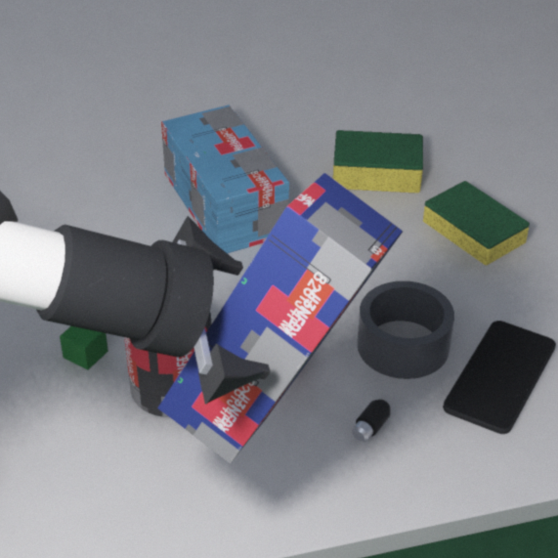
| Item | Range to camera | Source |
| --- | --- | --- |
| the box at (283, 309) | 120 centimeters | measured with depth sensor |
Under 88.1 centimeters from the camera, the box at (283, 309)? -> no
